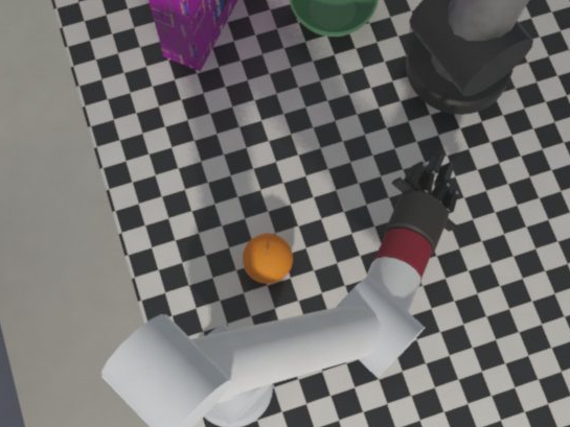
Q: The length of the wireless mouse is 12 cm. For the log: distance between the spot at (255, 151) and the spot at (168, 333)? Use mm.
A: 471mm.
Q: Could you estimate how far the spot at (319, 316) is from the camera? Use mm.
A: 886mm.
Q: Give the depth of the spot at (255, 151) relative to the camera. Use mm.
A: 1185mm.
